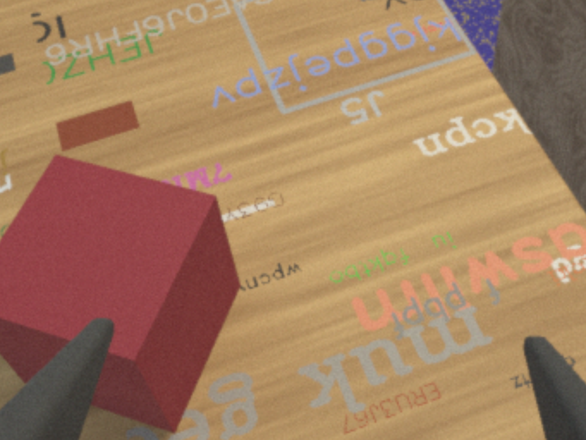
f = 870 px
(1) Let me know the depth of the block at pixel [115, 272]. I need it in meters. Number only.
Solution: 0.245
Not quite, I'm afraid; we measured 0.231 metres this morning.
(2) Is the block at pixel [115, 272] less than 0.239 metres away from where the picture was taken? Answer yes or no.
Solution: yes
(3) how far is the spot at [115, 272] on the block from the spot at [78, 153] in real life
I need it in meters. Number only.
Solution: 0.104
